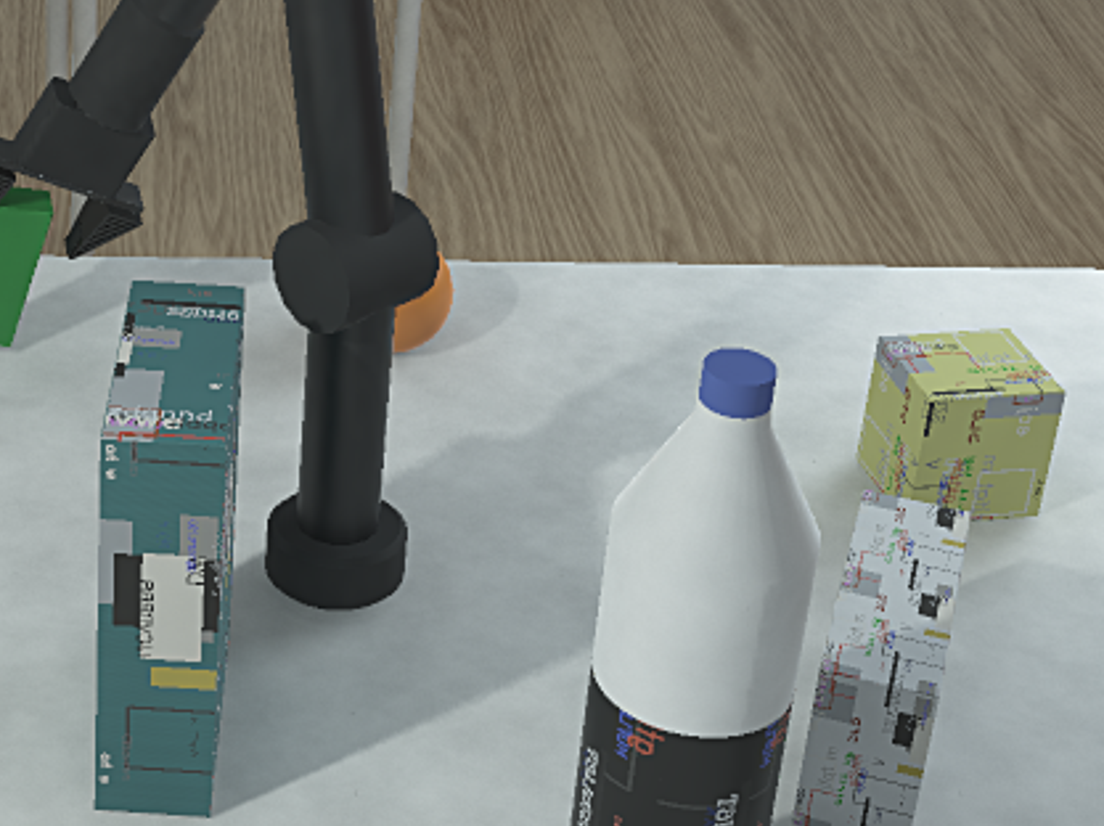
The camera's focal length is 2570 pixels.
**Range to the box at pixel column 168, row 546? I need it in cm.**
118.1 cm.

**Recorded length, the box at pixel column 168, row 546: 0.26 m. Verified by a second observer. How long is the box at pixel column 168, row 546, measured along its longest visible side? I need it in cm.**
26 cm.

